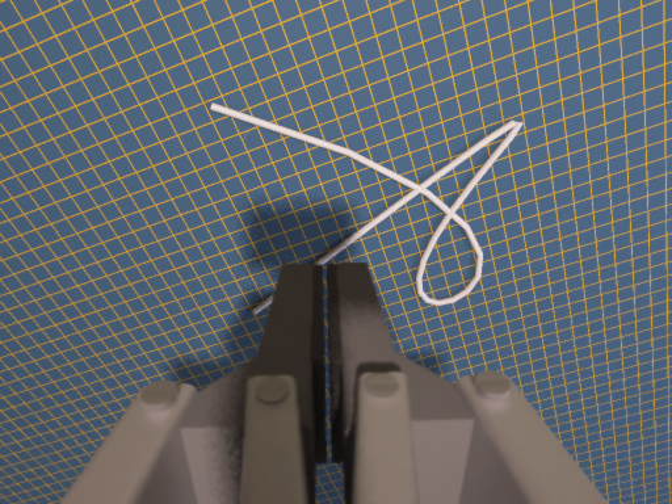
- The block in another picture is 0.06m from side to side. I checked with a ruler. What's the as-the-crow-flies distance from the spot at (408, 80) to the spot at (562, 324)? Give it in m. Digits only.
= 0.162
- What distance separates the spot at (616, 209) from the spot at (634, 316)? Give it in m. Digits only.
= 0.072
